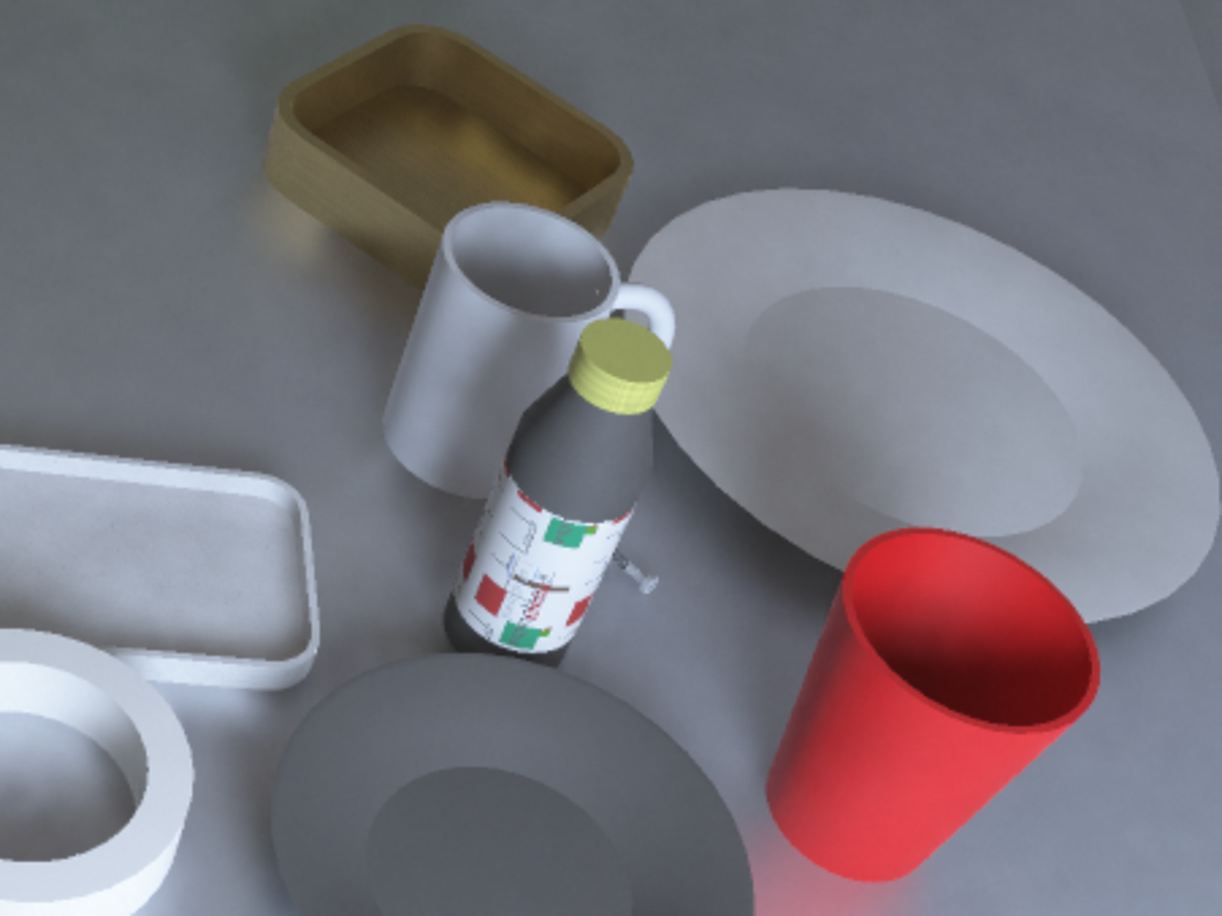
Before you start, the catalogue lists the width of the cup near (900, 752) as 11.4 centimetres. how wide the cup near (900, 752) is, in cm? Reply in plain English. 11.4 centimetres
